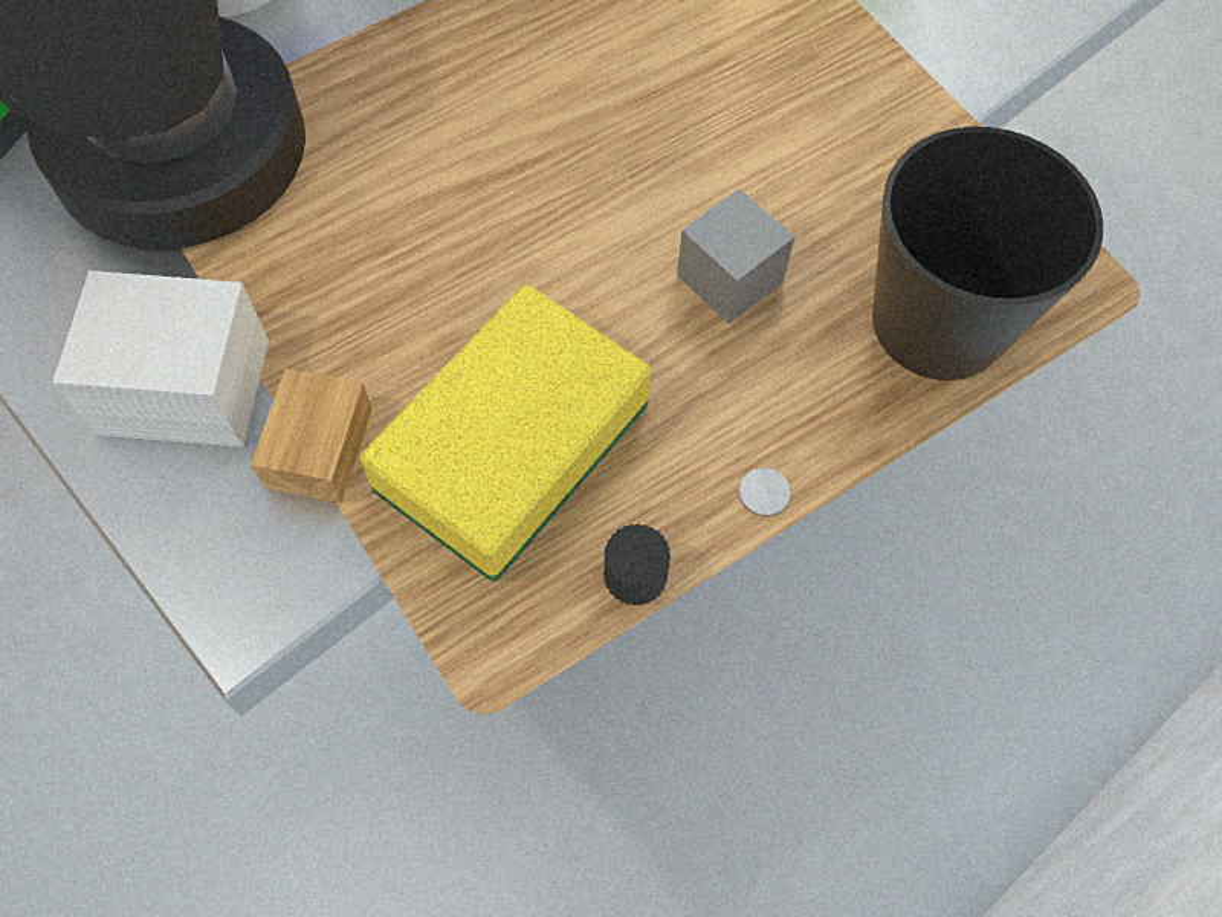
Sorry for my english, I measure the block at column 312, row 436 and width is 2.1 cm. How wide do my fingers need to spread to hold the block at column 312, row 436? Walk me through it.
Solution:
Real span: about 2.1 cm (as stated)
So the width is 2.1 cm.
